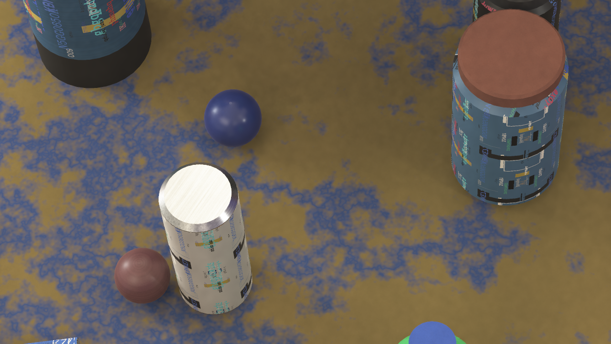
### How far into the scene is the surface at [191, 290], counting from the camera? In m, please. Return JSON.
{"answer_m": 1.43}

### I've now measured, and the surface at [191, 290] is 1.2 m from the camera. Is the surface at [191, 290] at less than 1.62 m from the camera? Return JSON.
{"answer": true}

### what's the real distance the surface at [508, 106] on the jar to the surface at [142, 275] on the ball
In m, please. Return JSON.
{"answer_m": 0.24}

